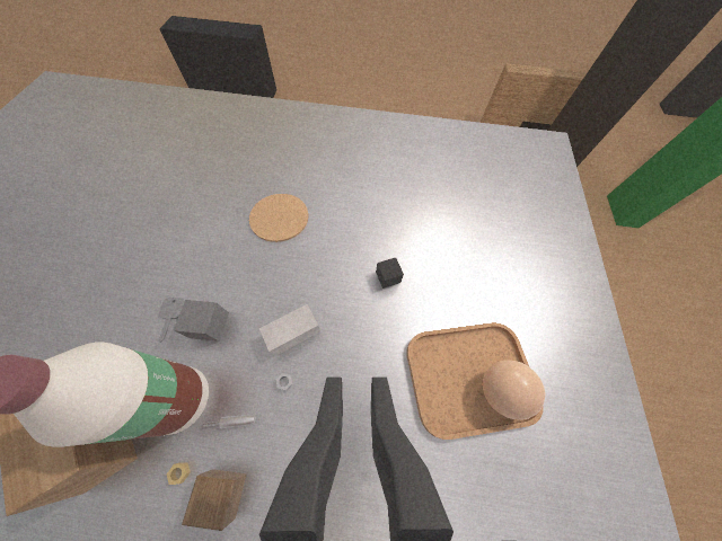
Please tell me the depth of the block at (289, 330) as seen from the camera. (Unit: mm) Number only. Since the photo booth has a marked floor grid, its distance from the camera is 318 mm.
318
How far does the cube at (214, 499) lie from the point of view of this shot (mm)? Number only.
243
